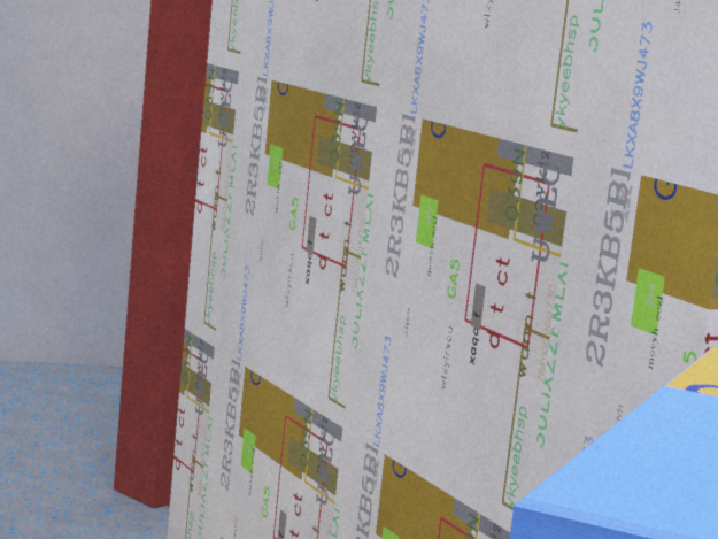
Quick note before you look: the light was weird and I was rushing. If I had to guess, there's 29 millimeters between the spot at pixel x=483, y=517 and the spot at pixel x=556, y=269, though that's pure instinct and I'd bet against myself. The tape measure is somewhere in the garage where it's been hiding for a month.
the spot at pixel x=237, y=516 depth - 402 millimeters.
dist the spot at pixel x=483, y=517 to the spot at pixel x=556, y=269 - 53 millimeters.
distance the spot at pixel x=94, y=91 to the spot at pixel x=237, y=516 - 3265 millimeters.
